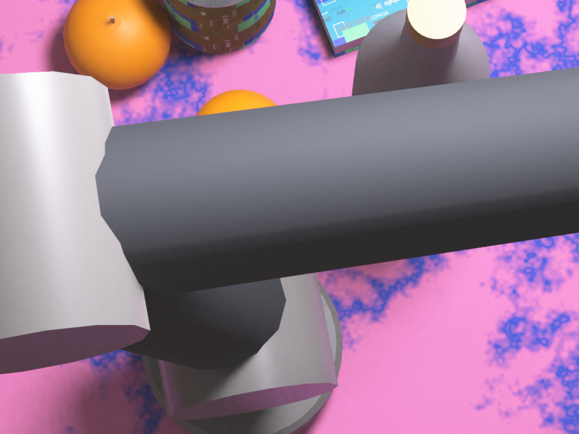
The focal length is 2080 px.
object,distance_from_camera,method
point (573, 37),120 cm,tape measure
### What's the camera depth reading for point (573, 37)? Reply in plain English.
The answer is 120 cm.

